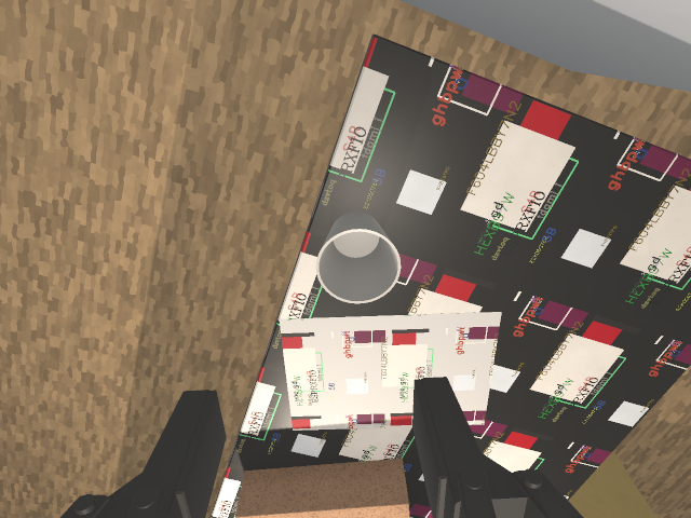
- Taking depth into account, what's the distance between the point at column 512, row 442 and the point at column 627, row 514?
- 109.4 cm.
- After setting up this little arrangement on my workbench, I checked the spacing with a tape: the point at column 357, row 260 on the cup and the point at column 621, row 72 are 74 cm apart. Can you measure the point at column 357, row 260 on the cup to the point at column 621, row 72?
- 74 cm.
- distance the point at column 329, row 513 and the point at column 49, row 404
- 159.2 cm.
